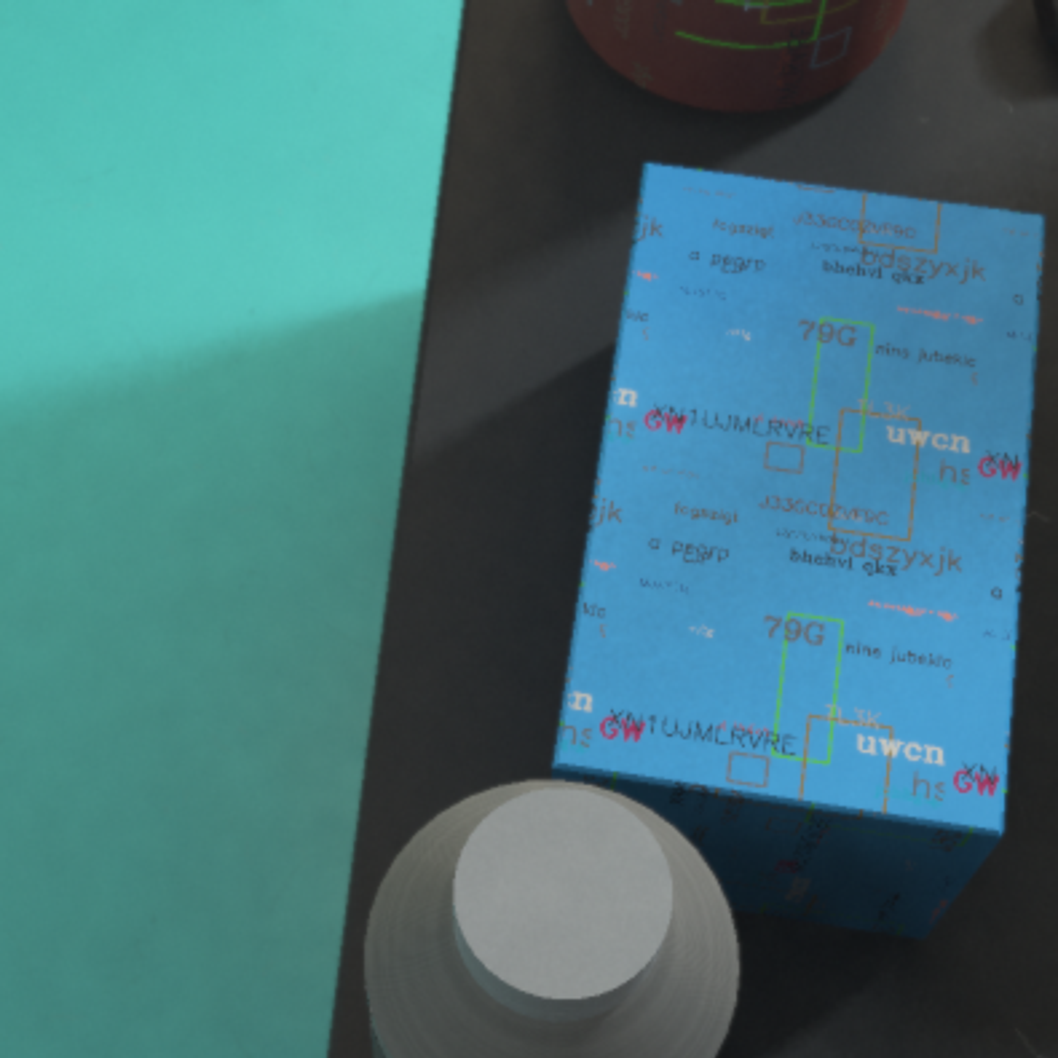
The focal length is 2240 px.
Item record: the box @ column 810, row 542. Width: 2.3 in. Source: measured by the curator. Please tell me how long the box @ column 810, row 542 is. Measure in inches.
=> Approximately 4.2 in
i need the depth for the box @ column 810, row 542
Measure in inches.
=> Approximately 12.1 in
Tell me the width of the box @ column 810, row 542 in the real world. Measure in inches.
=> 2.3 in
